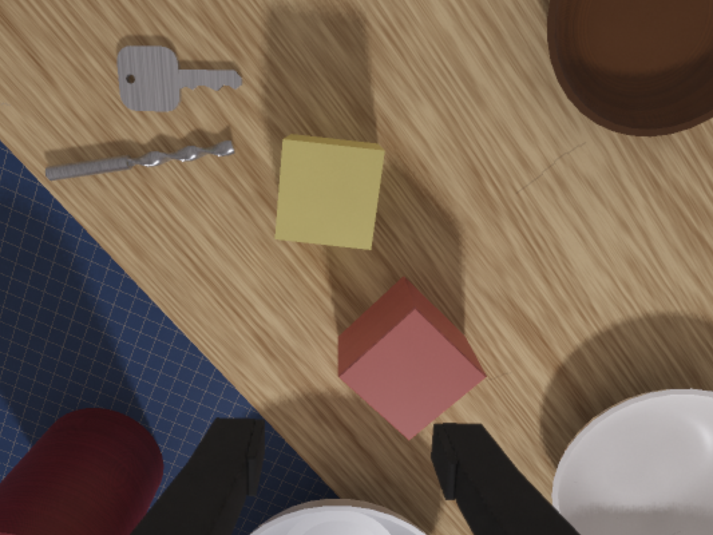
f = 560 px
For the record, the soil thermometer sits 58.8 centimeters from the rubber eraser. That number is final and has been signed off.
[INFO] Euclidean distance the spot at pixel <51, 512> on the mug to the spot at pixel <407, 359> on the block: 16.4 centimeters
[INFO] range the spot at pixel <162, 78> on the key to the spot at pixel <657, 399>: 28.6 centimeters
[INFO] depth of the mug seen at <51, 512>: 22.3 centimeters
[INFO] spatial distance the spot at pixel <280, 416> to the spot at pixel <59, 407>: 12.3 centimeters
